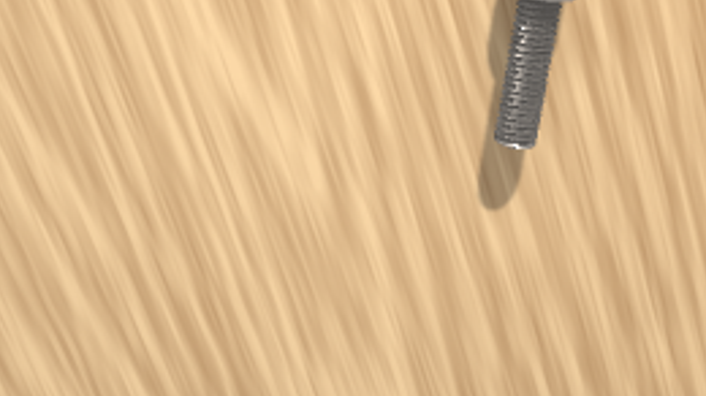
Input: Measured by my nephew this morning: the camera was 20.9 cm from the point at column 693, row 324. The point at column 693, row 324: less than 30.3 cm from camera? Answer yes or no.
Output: Yes.
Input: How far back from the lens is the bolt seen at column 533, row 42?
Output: 17.8 cm from the camera.
